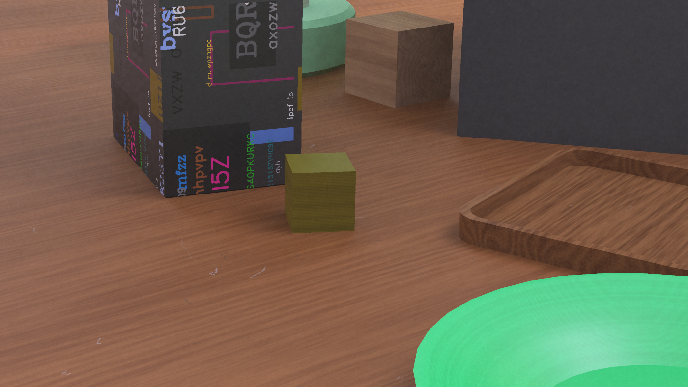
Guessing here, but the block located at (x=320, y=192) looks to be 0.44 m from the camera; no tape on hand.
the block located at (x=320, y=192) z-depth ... 0.5 m
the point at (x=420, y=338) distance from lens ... 0.41 m
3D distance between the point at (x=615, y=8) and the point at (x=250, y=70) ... 0.19 m
